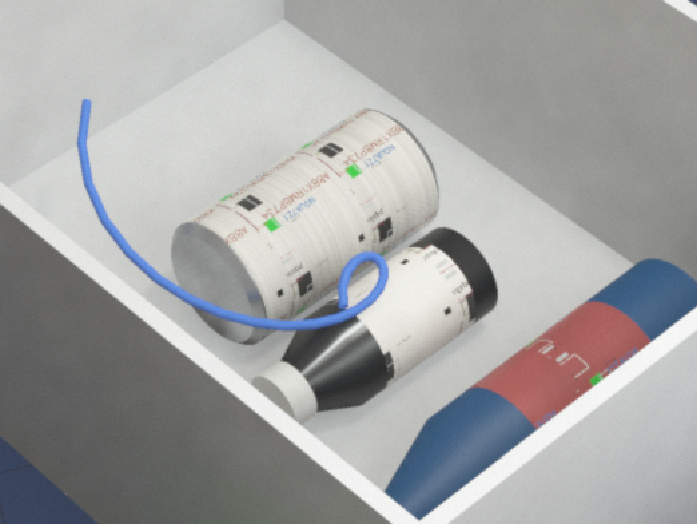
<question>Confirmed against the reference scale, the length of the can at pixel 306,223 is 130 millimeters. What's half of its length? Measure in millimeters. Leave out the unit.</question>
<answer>65</answer>
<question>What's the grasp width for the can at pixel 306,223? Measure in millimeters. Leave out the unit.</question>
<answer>62</answer>
